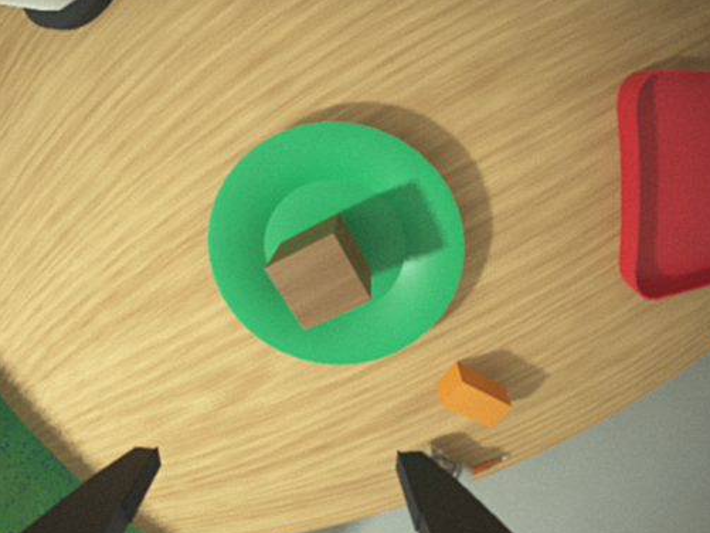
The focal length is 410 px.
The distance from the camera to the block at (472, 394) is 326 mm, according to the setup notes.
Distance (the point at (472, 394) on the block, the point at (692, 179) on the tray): 276 mm
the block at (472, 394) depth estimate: 326 mm
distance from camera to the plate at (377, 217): 298 mm
